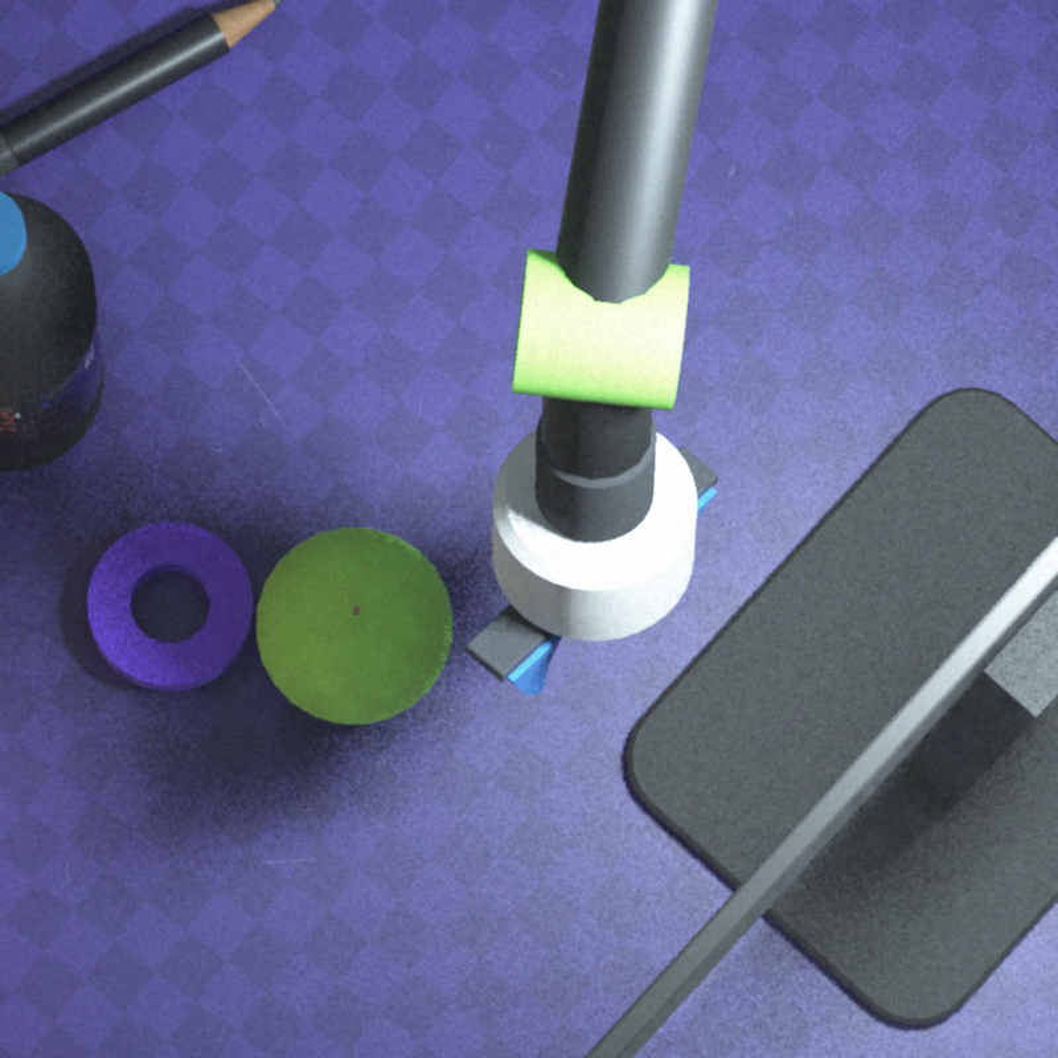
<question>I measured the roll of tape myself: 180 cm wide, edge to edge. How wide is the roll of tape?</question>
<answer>180 cm can't be right. It looks like about 7 cm.</answer>
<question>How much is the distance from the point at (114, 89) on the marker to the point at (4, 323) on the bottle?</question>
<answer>approximately 25 cm</answer>
